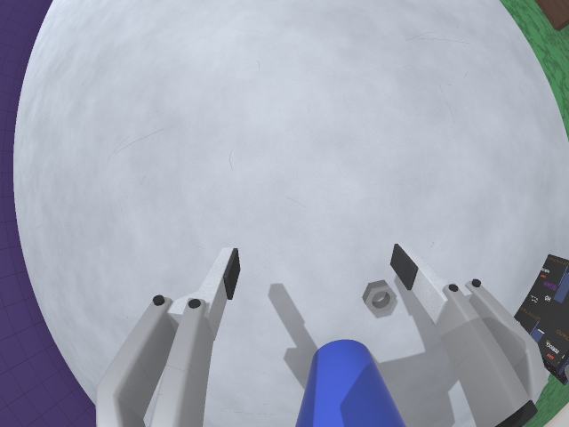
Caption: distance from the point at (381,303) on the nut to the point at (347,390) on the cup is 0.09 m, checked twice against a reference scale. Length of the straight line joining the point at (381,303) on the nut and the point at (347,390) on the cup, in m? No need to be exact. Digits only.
0.09

